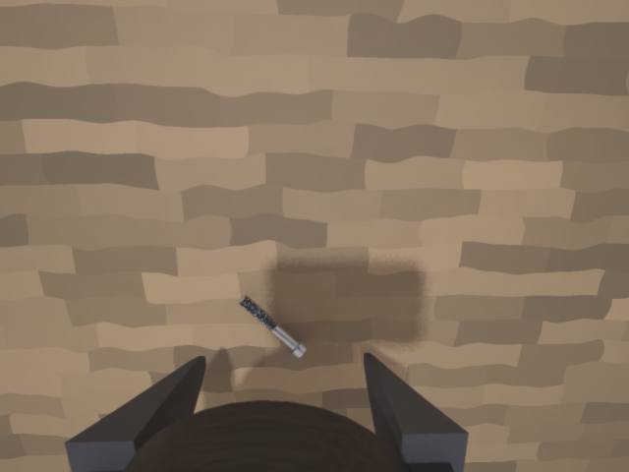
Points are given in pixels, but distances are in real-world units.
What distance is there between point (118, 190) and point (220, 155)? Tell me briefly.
Close to 0.046 m.
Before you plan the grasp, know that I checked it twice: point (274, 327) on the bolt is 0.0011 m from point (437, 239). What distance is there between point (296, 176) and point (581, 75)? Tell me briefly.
Approximately 0.123 m.
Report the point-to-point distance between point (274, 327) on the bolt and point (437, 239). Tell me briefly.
0.0011 m can't be right. It looks like about 0.085 m.
